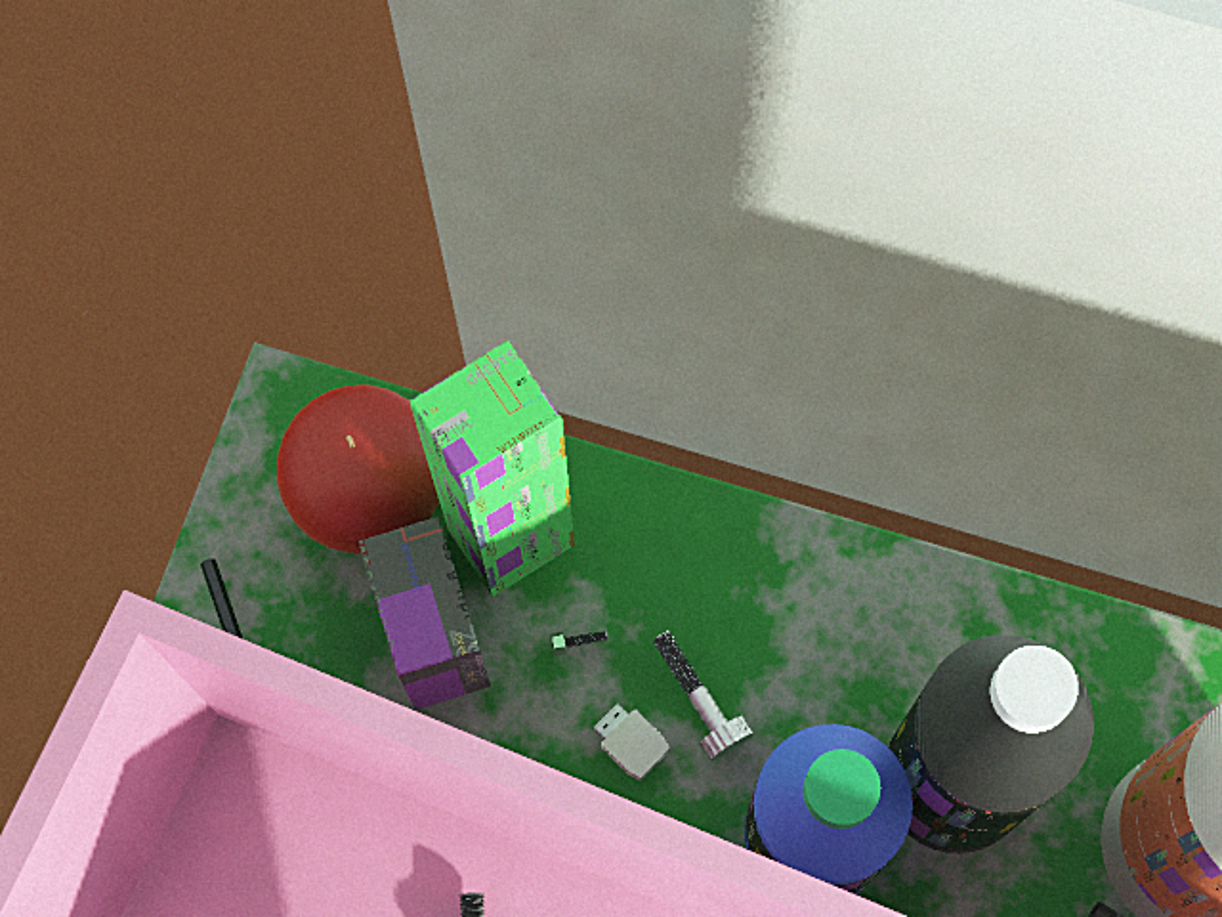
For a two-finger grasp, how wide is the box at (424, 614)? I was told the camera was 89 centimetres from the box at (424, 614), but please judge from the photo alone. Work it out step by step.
Depth ≈ 93.0 cm
Opposite edges: (384, 626), (463, 602)
Size in the image = √((463 − 384)² + (626 − 602)²) = 83 px
Focal length ≈ 2140 px
Physical size = depth × size in the image / focal length = 93.0 × 83 / 2140 = 3.6 cm
